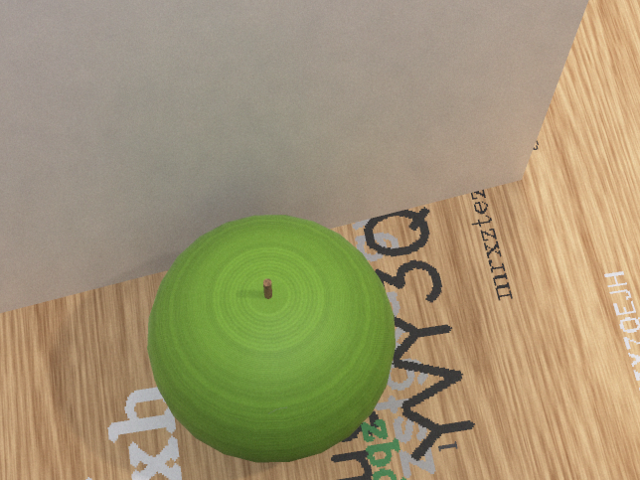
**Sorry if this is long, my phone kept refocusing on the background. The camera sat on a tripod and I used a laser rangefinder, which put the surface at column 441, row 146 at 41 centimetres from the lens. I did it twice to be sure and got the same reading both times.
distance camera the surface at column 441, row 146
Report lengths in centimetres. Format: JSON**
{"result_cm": 41}

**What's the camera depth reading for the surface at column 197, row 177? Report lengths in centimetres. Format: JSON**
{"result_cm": 37.9}

